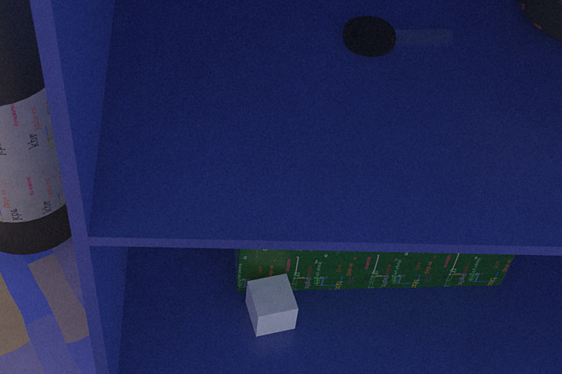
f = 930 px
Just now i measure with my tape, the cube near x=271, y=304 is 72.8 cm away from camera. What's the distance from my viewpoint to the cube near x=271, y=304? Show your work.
Depth ≈ 72.8 cm, as given
So the depth is 72.8 cm.
